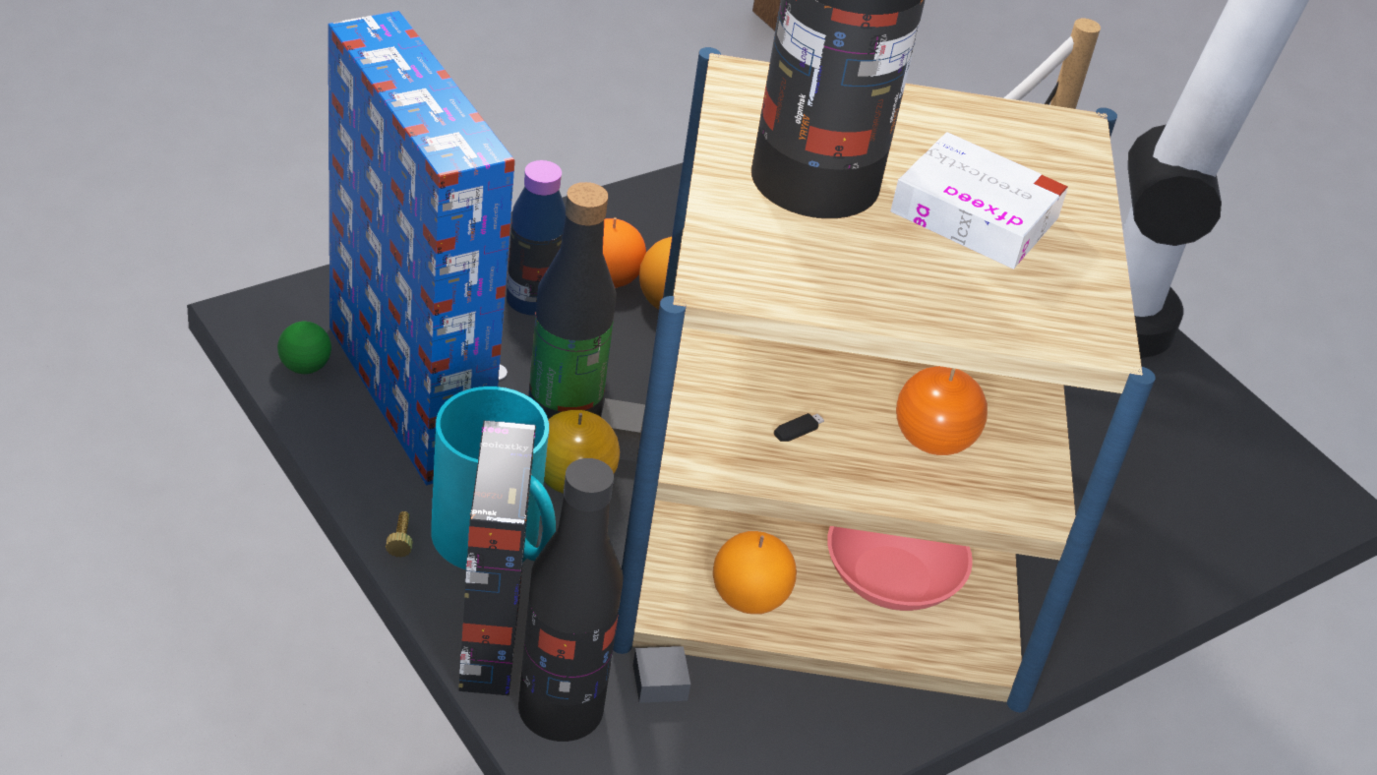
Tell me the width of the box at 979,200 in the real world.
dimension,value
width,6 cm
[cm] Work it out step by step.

Real span = 6.0 cm (from the question)
So the width is 6.0 cm.
